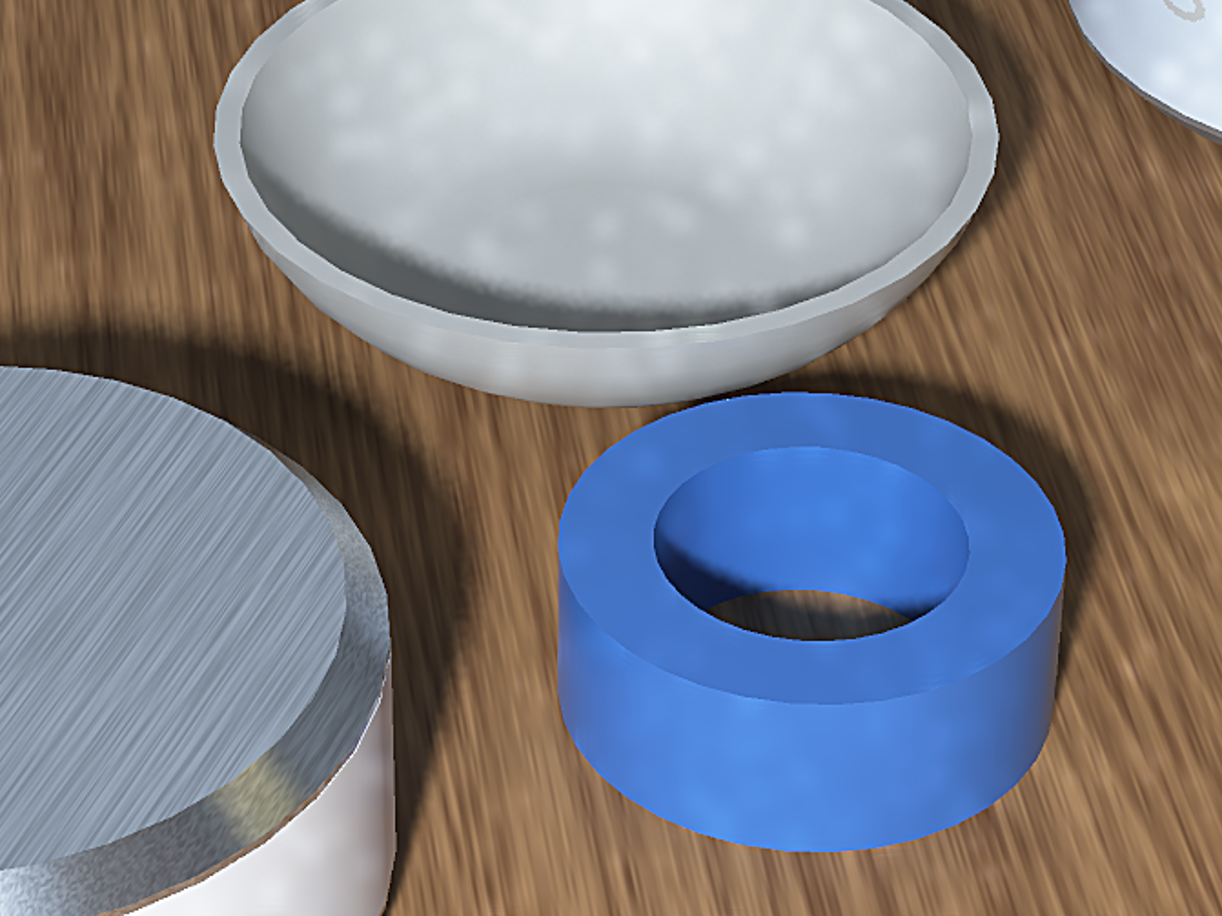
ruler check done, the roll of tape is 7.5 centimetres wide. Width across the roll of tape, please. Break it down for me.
Physical span ≈ 7.5 cm (given)
Answer: 7.5 cm
